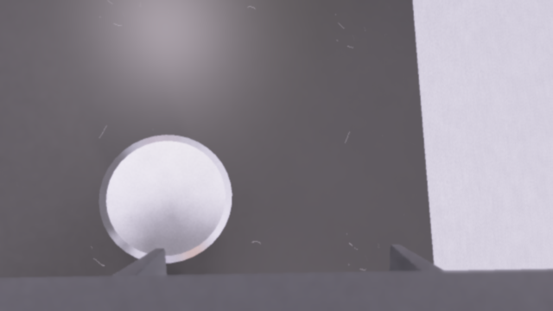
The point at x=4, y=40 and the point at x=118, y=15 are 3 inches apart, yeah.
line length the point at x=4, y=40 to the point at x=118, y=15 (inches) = 3
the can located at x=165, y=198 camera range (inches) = 7
